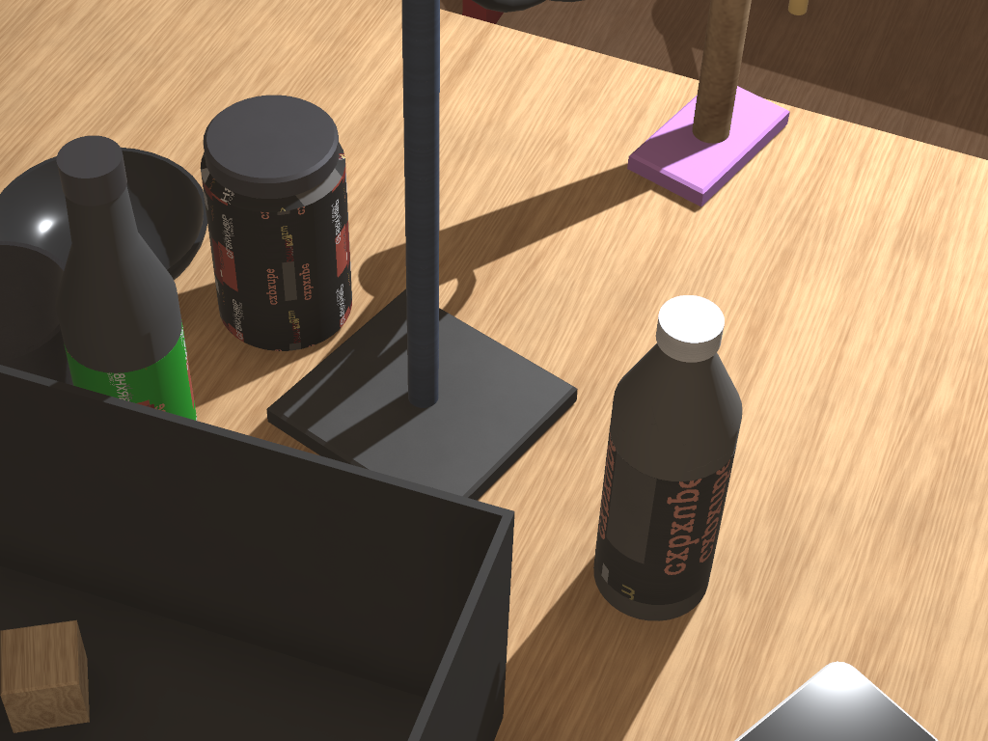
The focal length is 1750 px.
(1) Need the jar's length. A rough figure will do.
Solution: 15 centimetres
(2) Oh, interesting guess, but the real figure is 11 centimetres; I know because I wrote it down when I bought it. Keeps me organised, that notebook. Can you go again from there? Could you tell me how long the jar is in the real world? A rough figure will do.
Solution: 11 centimetres
